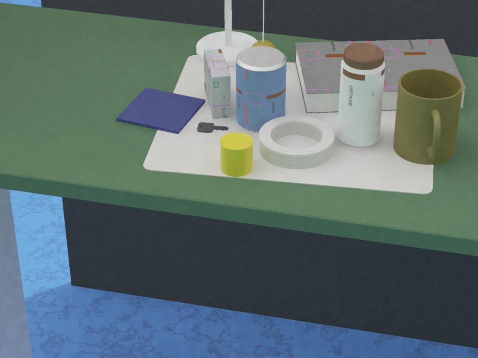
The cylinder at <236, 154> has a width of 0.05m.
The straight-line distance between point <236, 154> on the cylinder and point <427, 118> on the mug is 0.3m.
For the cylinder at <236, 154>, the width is 0.05m.
